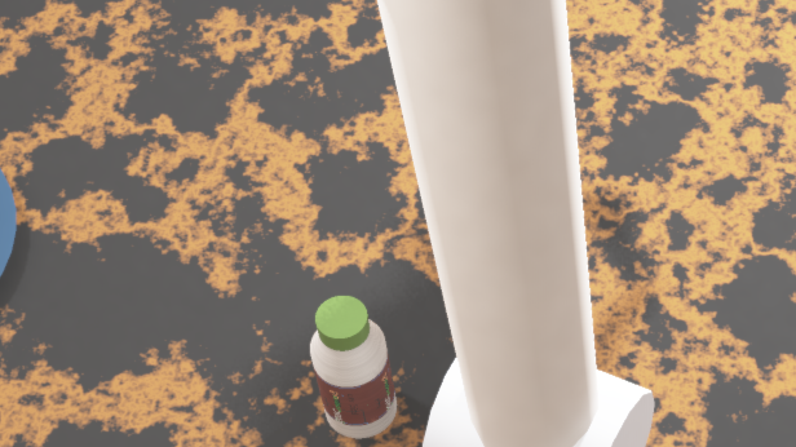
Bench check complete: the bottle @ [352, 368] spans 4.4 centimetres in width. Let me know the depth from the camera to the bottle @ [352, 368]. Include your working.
Real size ≈ 4.4 cm (your figure)
Opposite edges: (315, 375), (388, 358)
Size in the image = √((388 - 315)² + (375 - 358)²) = 75 px
Focal length ≈ 1840 px
Depth = focal length × real size / size in the image = 1840 × 4.4 / 75 = 107.9 cm
